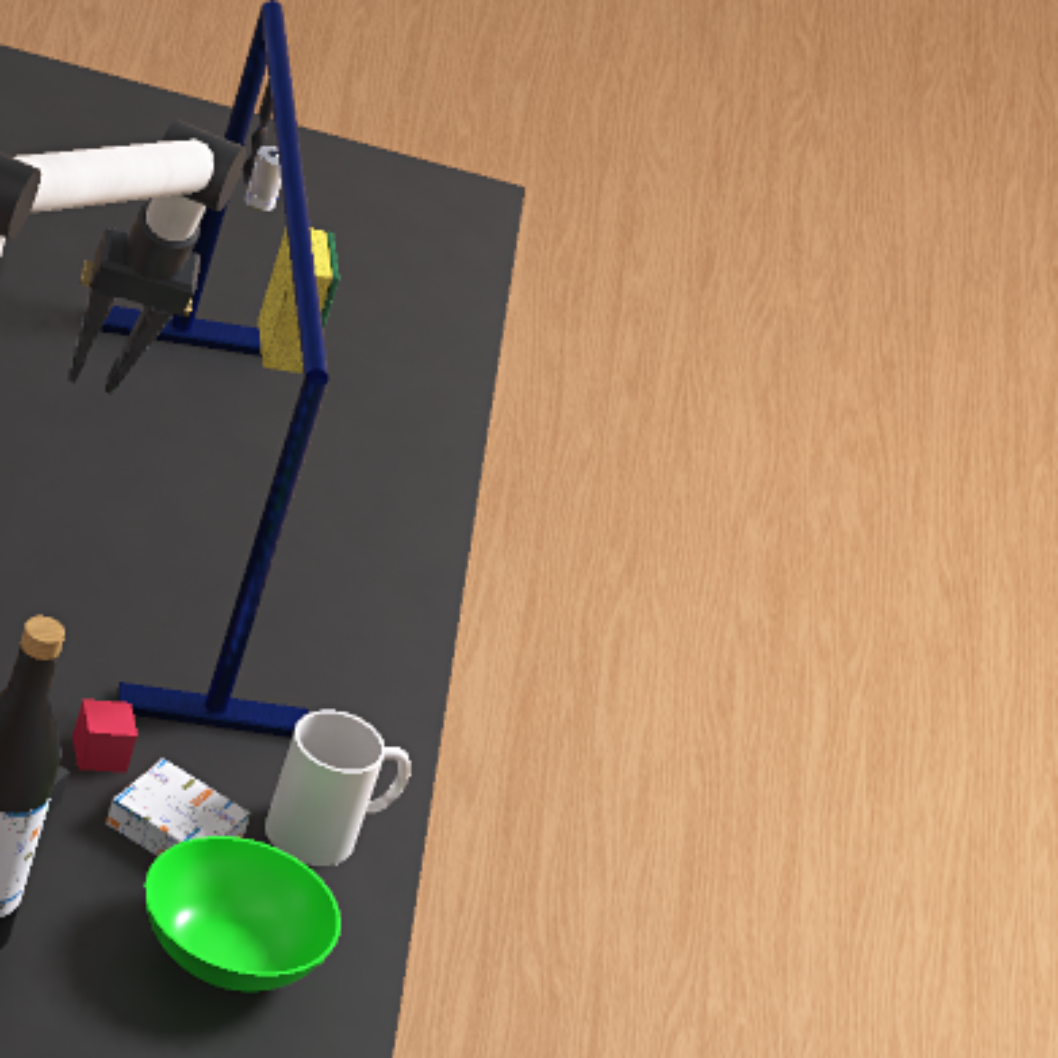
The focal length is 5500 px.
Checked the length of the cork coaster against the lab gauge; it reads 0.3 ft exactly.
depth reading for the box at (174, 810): 14.4 ft
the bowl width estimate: 0.5 ft
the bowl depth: 14.2 ft
